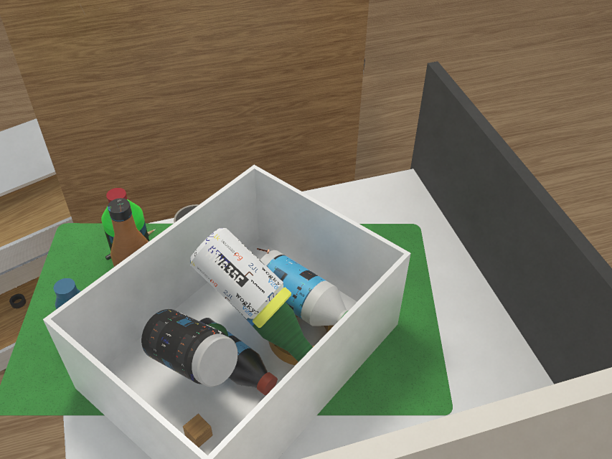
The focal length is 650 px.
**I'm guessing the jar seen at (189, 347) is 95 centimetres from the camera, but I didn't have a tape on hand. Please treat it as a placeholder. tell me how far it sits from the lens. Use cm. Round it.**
Approximately 83 centimetres.

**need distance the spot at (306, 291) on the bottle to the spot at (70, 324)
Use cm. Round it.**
Approximately 33 centimetres.

